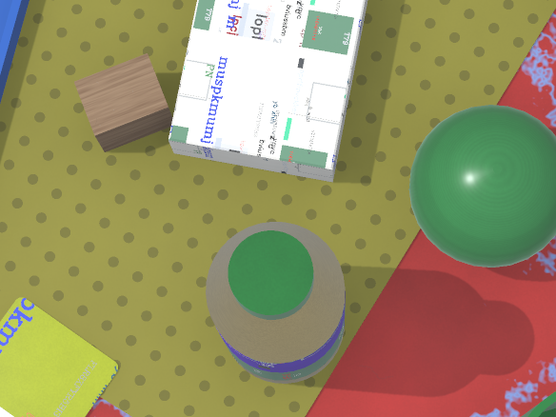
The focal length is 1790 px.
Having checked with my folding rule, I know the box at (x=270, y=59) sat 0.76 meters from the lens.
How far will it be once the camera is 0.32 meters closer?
That would be 0.44 meters.
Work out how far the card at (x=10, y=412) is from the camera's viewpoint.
That's 0.762 meters.
